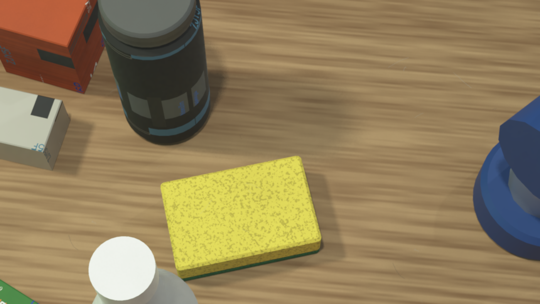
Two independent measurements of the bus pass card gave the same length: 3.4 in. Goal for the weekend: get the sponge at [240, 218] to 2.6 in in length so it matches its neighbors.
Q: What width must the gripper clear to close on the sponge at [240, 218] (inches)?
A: 2.7 in.
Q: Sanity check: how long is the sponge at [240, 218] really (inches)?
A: 3.9 in.
